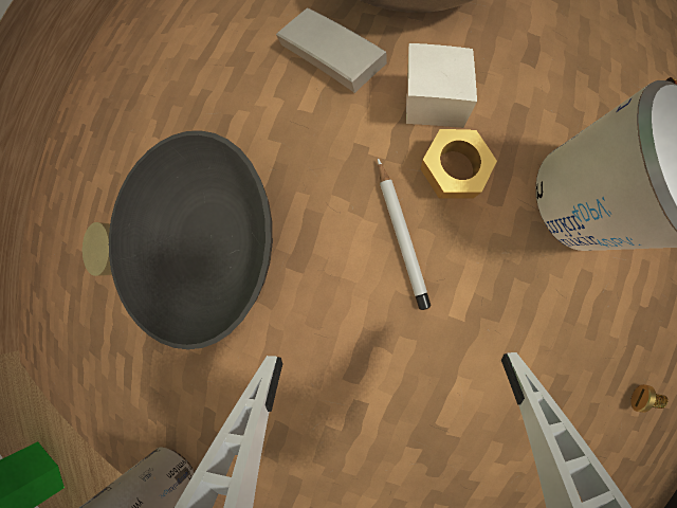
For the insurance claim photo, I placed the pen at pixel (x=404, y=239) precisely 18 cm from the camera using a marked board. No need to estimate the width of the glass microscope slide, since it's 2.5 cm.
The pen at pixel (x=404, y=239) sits 18 cm from the camera.
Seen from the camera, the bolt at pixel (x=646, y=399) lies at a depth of 13.2 cm.
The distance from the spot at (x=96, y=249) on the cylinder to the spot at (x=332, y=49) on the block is 22.4 cm.
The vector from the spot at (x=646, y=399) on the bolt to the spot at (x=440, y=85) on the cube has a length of 27.1 cm.
